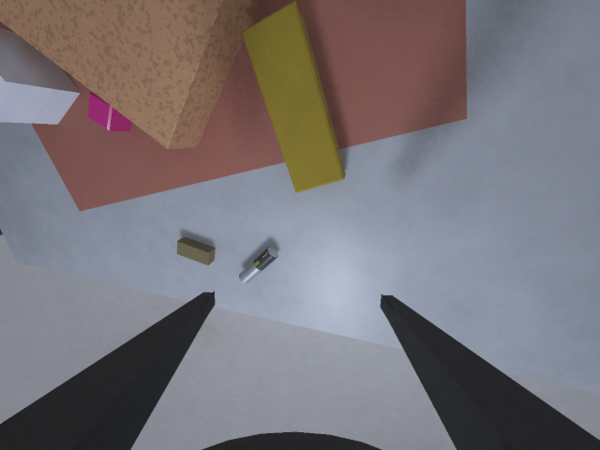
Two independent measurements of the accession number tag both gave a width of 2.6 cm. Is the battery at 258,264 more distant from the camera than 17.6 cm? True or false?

true

